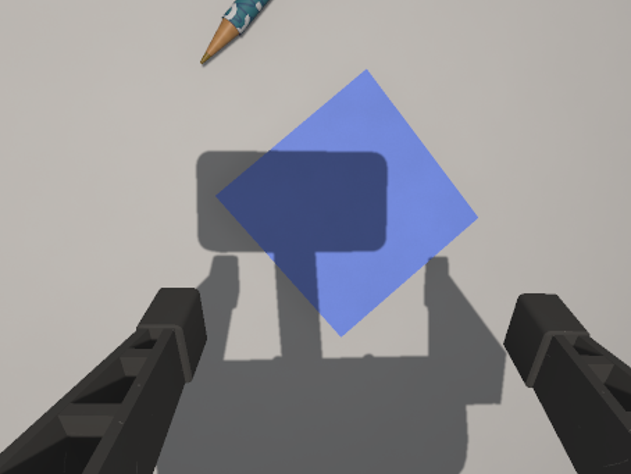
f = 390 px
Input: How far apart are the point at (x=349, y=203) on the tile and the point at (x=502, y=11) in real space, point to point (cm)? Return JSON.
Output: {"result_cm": 12.2}
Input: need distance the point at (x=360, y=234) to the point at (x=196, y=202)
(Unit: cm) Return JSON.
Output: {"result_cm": 7.9}
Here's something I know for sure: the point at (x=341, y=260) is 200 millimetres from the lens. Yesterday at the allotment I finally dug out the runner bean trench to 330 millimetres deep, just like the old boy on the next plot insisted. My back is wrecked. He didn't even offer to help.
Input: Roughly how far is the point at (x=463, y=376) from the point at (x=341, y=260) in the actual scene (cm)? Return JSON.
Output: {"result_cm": 10}
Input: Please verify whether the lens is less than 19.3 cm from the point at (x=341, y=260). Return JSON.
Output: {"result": false}
